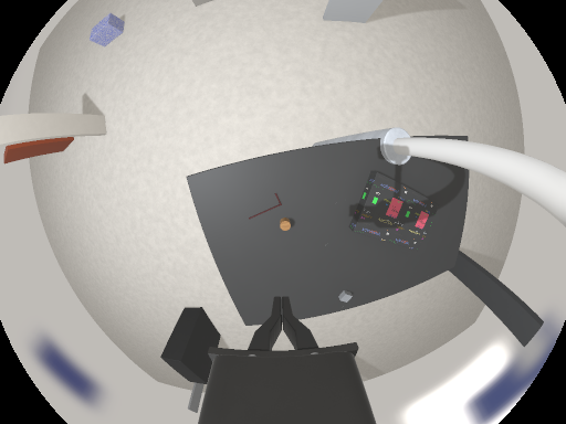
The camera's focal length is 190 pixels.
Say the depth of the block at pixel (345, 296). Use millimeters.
around 492 mm
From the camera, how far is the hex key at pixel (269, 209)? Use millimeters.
around 419 mm
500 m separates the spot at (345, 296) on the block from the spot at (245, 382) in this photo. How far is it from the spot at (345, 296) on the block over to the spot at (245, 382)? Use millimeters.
500 m can't be right. It looks like about 502 mm.
